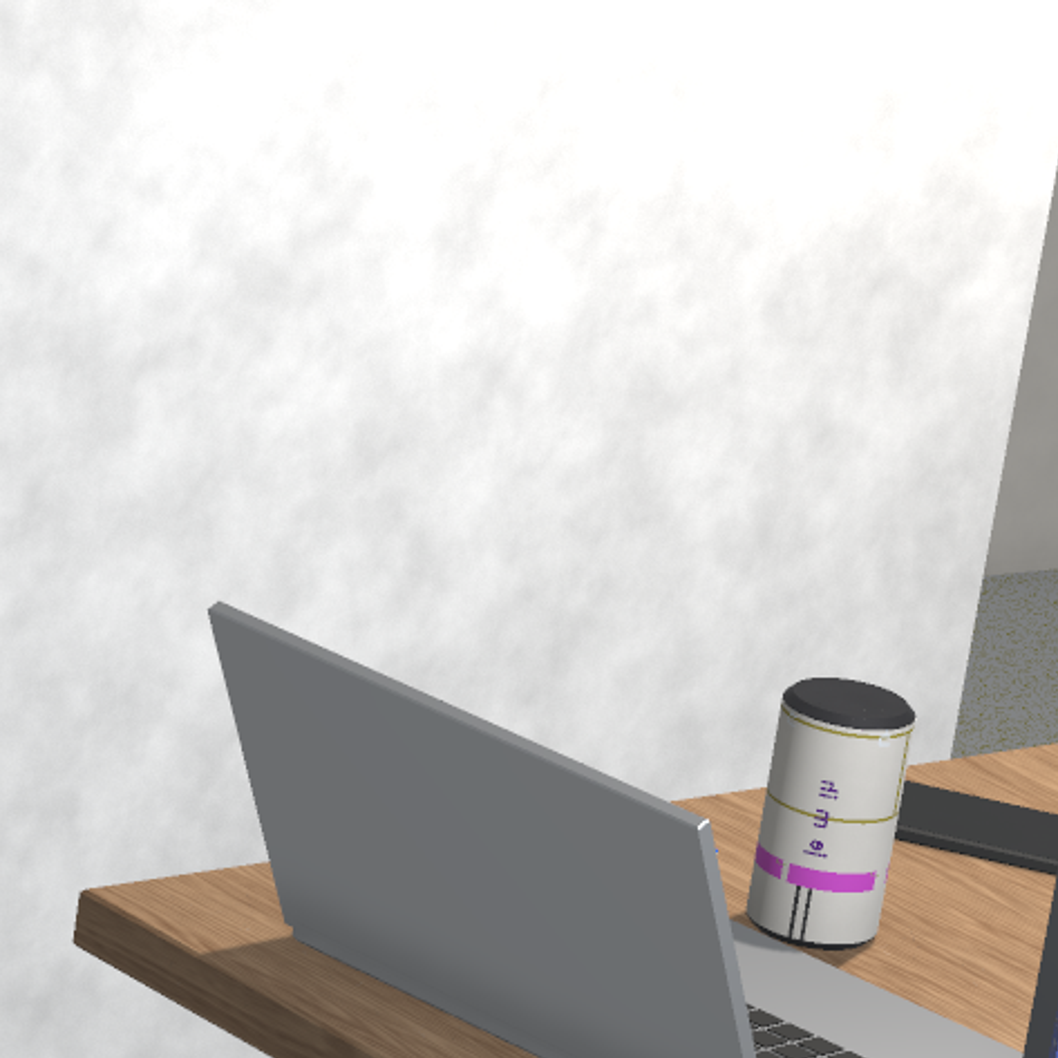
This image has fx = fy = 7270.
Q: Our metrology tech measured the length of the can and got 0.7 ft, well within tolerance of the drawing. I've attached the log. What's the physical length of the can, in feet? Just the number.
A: 0.7
